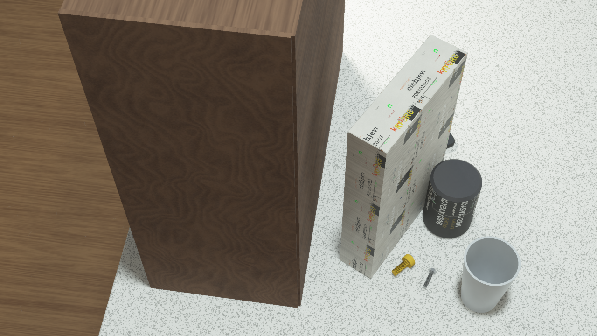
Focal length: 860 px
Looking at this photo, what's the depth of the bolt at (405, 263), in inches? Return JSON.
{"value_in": 49.3}
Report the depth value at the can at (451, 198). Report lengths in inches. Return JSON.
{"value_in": 47.3}
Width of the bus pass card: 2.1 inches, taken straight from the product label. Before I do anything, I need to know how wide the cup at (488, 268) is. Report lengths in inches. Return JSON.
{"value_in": 3}
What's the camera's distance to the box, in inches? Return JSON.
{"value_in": 40.8}
